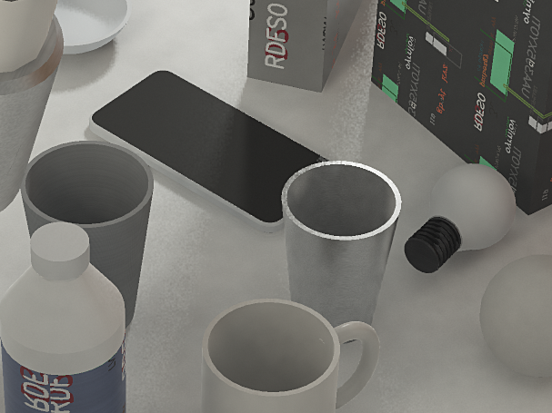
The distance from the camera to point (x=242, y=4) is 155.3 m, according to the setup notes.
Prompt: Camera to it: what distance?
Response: That 155.3 m doesn't fit this picture. I'd estimate 155.3 cm.

